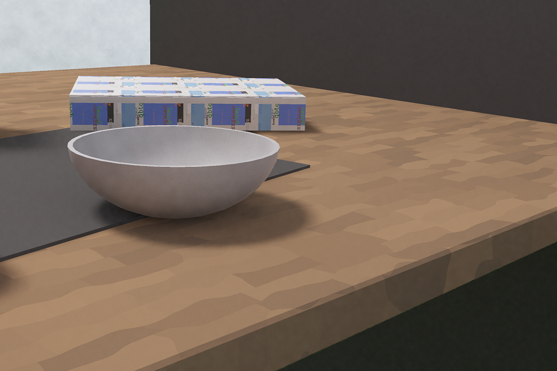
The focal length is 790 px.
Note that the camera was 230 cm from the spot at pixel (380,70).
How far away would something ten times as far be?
It works out to 2300 cm.
